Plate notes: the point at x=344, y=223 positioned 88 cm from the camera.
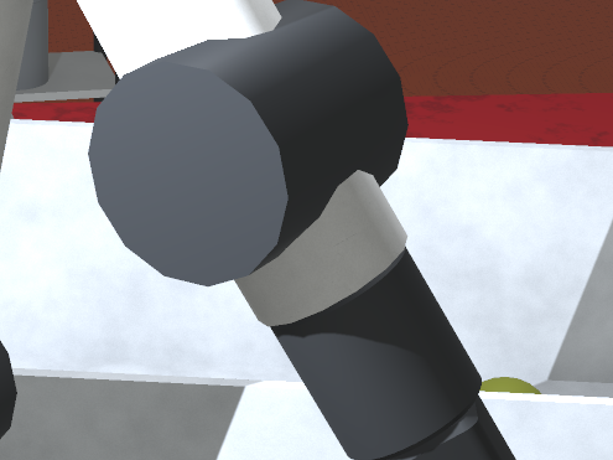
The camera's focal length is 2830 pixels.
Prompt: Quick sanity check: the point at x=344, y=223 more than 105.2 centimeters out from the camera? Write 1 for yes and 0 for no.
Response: 0

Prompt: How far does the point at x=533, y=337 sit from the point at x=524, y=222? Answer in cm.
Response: about 6.3 centimeters

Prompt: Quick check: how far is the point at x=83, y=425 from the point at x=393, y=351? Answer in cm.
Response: about 28.7 centimeters

